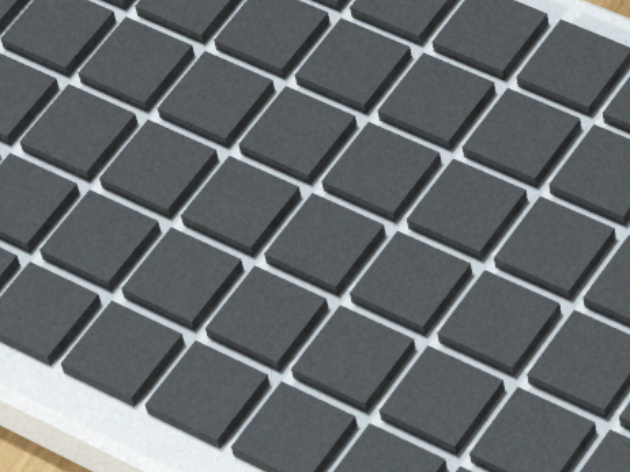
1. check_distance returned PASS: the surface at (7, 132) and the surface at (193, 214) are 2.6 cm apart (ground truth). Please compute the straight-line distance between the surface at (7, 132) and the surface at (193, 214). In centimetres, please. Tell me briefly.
2.6 cm
